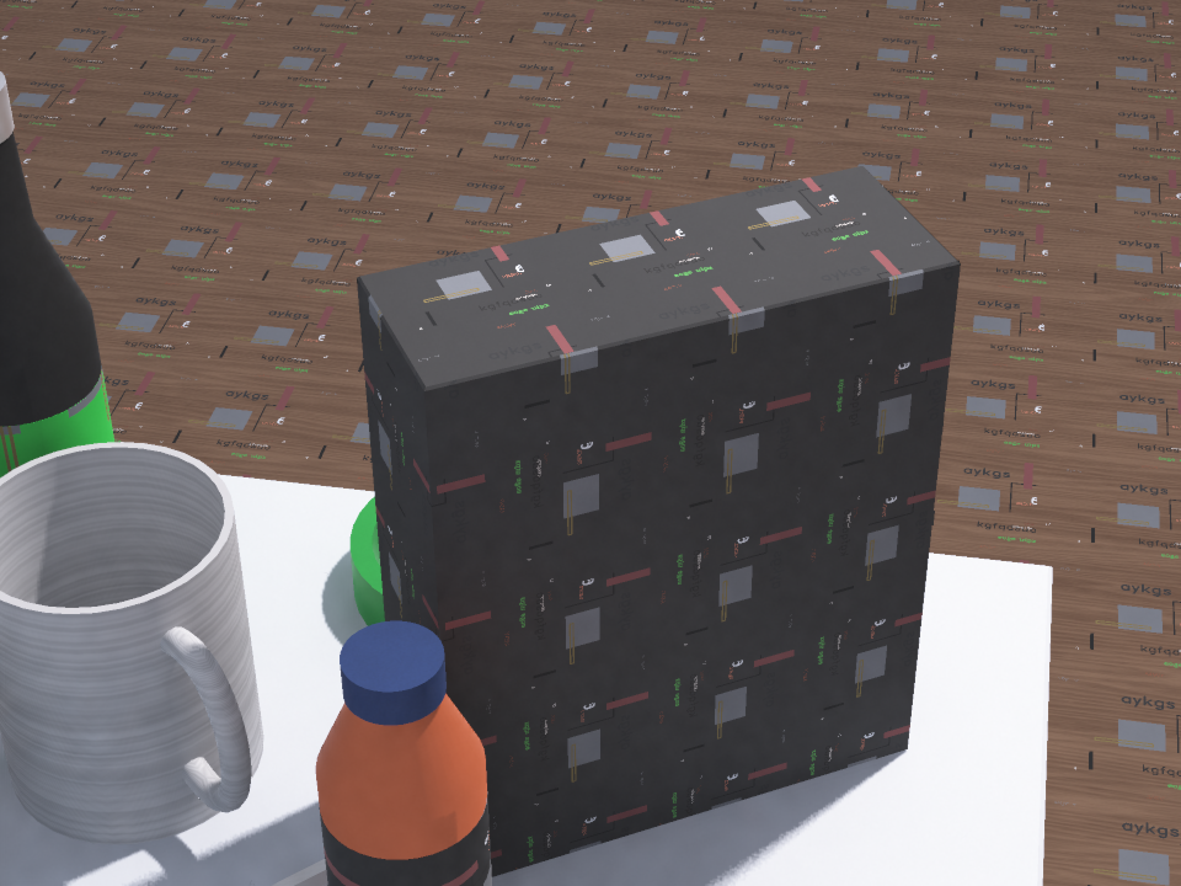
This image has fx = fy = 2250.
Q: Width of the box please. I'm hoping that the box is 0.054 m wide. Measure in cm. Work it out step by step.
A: Depth ≈ 73.6 cm
Opposite edges: (383, 586), (938, 464)
Size in the image = √((938 - 383)² + (586 - 464)²) = 568 px
Actual size = depth × size in the image / focal length = 73.6 × 568 / 2250 = 18.6 cm
